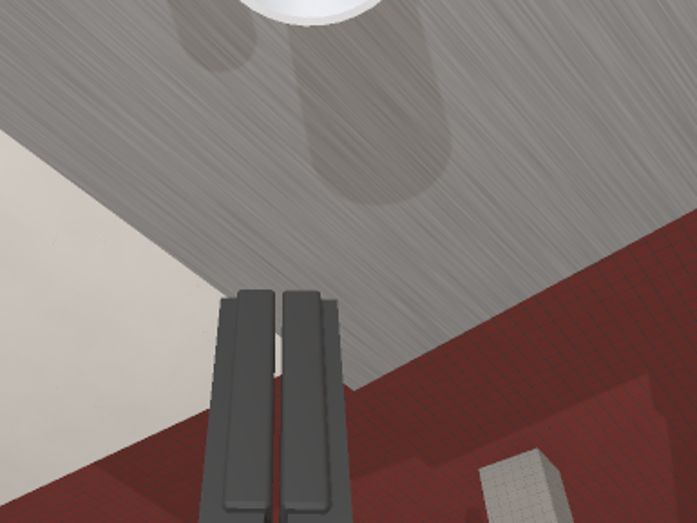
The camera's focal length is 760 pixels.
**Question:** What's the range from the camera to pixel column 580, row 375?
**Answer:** 65.9 inches

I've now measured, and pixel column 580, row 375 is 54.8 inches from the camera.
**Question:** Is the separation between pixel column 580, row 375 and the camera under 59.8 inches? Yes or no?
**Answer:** Yes

